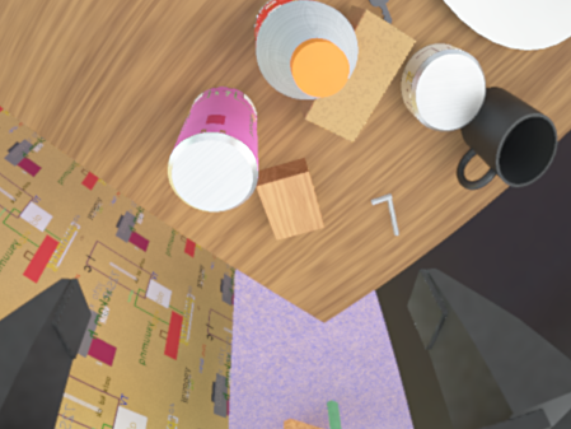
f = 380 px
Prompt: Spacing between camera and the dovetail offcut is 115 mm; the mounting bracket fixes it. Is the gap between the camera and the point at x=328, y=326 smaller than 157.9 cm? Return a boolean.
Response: false

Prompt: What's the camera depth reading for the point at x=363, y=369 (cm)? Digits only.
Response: 239.4

